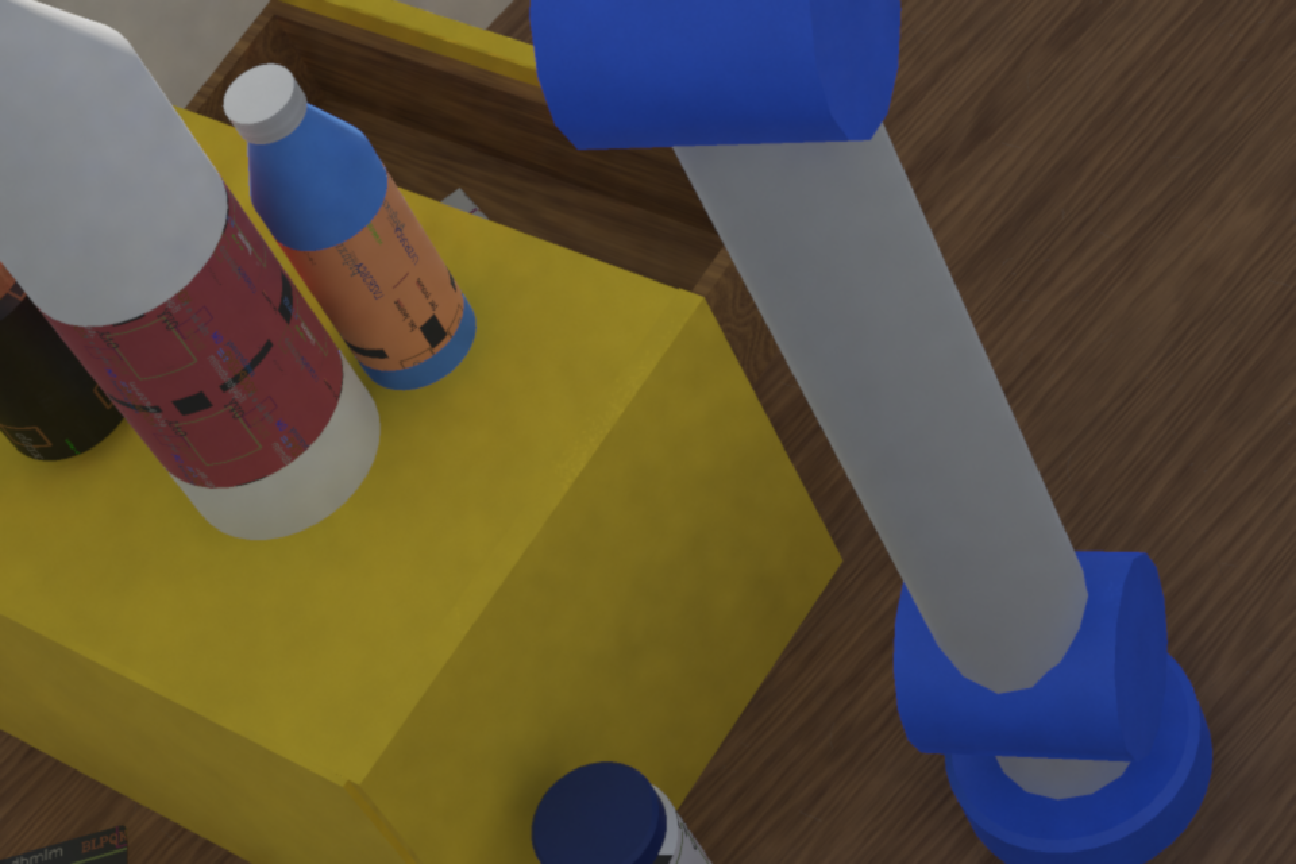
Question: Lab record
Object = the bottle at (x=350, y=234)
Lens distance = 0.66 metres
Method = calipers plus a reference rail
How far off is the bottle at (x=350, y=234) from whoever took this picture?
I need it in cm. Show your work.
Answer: Depth = 66.0 cm (given)
So the depth is 66.0 cm.
